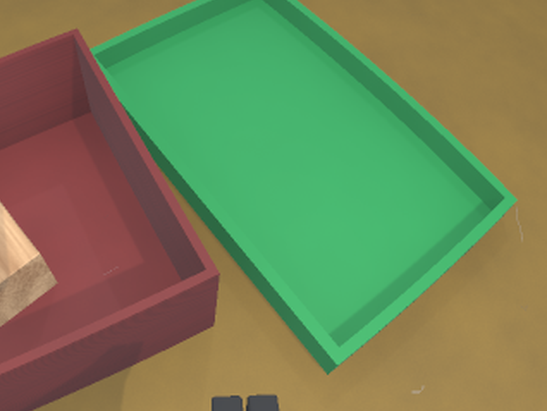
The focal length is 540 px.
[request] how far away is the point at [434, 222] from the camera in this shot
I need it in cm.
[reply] It's about 24.9 cm away.
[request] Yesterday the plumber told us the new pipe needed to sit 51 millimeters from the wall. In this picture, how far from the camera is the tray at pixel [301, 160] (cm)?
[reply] It's roughly 25.7 cm from the lens.
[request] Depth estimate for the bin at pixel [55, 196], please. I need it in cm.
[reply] Looks like 23.1 cm.
